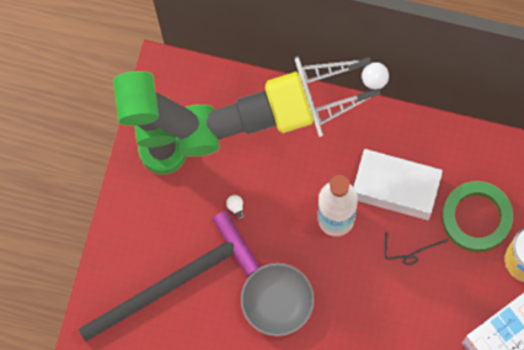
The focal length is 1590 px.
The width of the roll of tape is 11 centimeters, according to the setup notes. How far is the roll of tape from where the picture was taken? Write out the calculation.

Real size ≈ 11.0 cm (given)
Edges: (448, 197), (506, 236)
Apparent size = √((506 - 448)² + (236 - 197)²) = 70 px
Distance = focal length × real size / apparent size = 1590 × 11.0 / 70 = 249.9 cm
